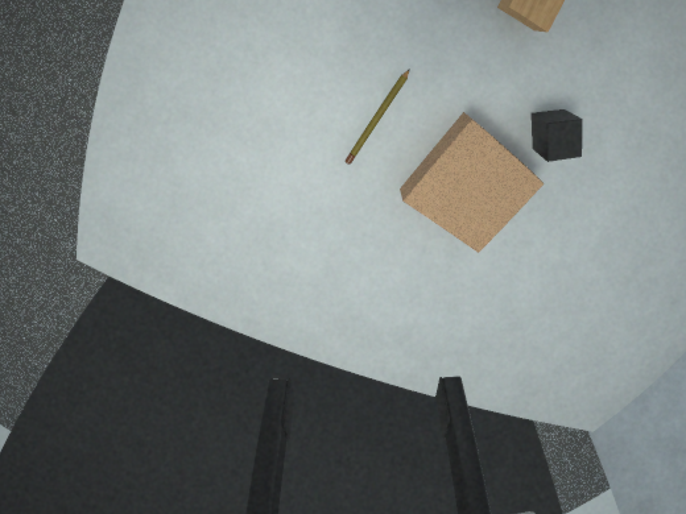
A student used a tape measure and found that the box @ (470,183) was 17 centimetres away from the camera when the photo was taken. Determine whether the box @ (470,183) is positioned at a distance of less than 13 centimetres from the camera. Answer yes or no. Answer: No
